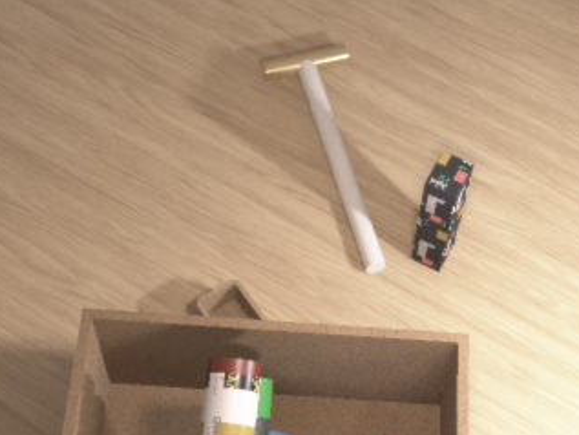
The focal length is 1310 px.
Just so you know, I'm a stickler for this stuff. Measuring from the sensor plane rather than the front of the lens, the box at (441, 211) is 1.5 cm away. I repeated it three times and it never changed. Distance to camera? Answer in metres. It looks closer to 1.46 m, so I'd double-check that 1.5 cm.
